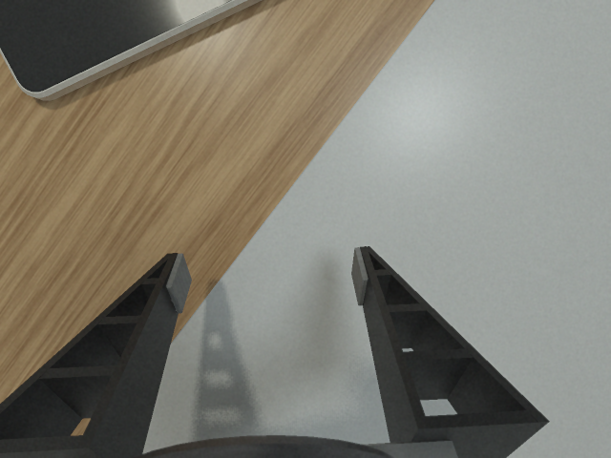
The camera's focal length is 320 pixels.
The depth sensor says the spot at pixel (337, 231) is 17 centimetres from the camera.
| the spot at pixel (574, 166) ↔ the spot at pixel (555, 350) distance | 10.2 centimetres |
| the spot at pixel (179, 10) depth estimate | 14.8 centimetres |
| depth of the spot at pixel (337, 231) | 17 centimetres |
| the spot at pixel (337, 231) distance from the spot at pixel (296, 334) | 6 centimetres |
